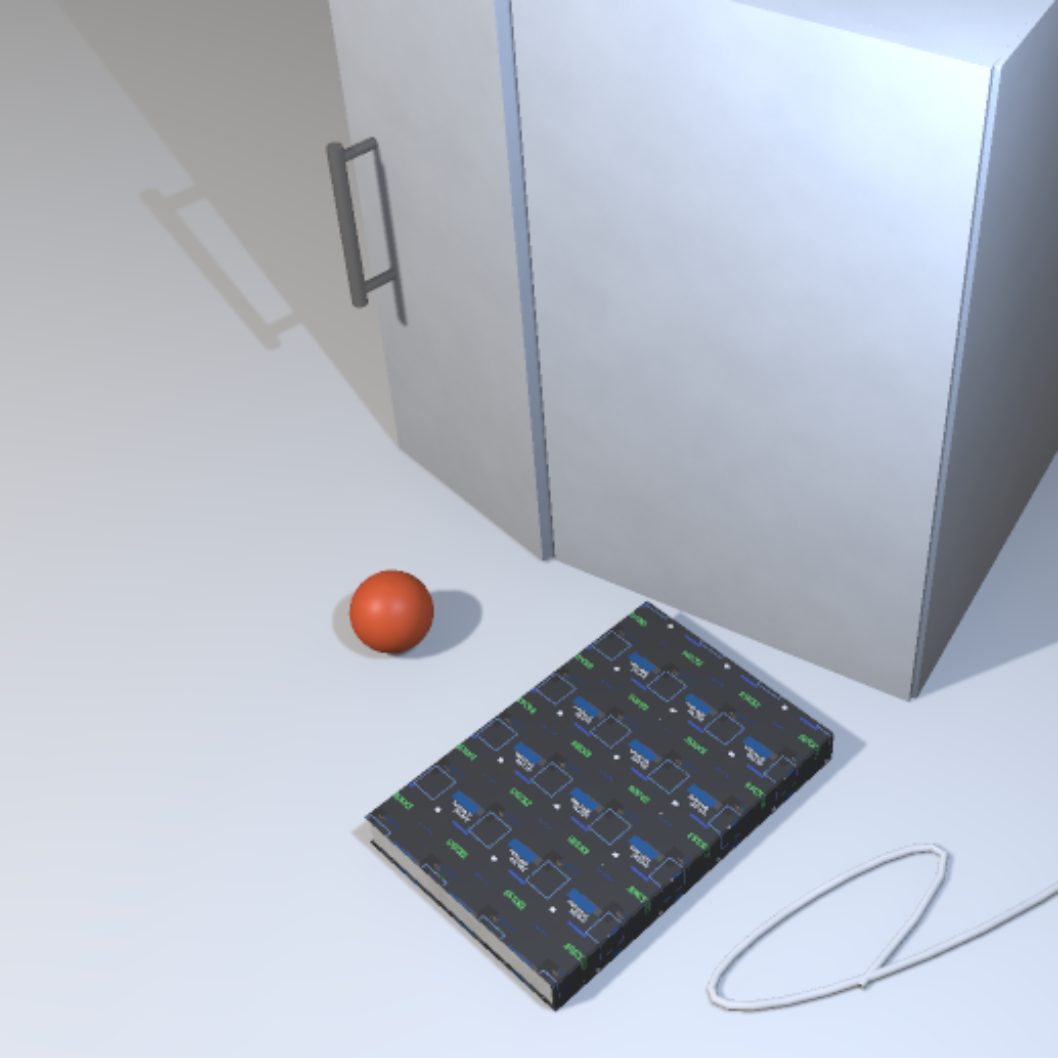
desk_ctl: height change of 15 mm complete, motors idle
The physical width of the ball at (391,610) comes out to 54 mm.
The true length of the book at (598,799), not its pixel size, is 247 mm.
